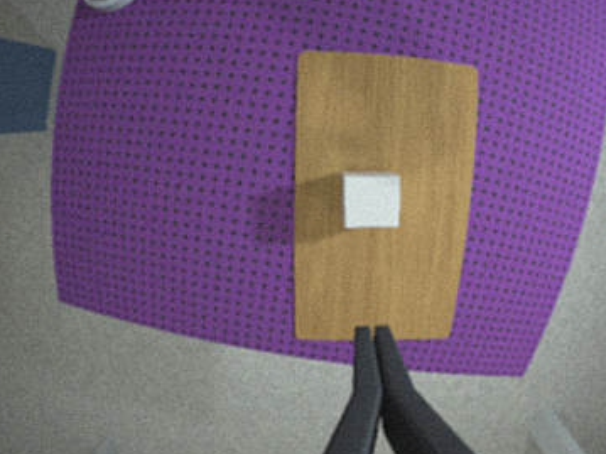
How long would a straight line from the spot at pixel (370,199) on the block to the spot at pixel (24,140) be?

About 173.9 cm apart.

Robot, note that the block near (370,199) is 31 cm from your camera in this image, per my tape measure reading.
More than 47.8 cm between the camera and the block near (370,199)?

no

